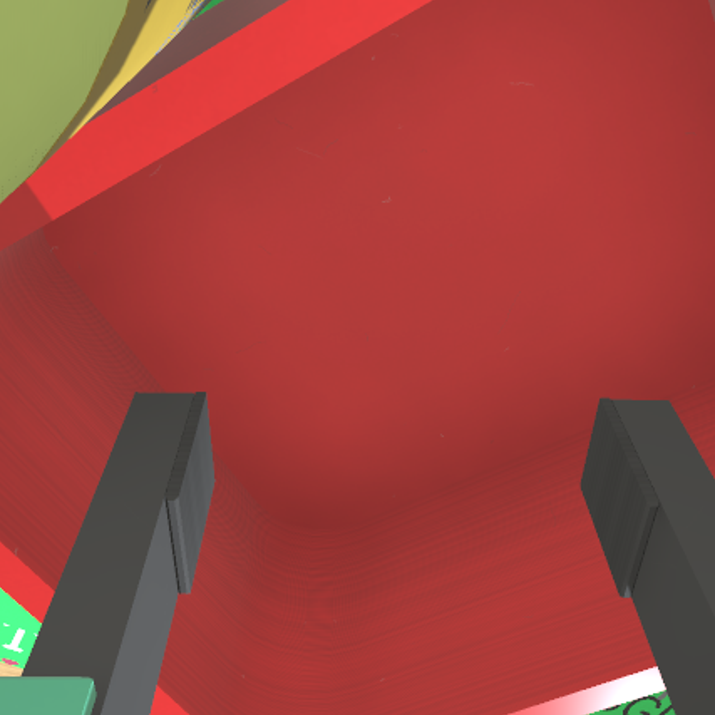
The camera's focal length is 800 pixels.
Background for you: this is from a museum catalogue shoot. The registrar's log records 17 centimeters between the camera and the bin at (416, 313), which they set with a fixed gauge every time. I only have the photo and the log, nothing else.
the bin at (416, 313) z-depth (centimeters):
17
